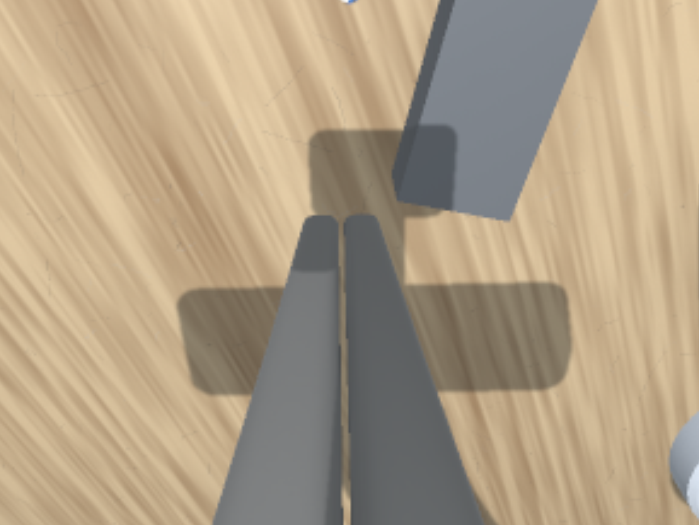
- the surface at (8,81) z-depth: 18.9 cm
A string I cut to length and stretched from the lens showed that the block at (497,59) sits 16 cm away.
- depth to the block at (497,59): 16 cm
